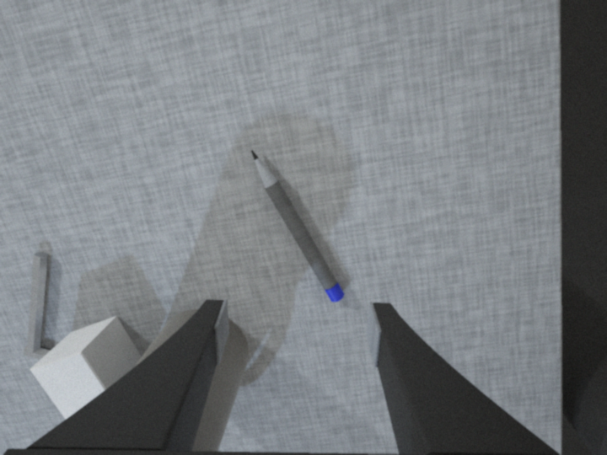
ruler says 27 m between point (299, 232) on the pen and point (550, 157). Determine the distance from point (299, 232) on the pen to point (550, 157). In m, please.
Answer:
27 m can't be right. It looks like about 0.155 m.
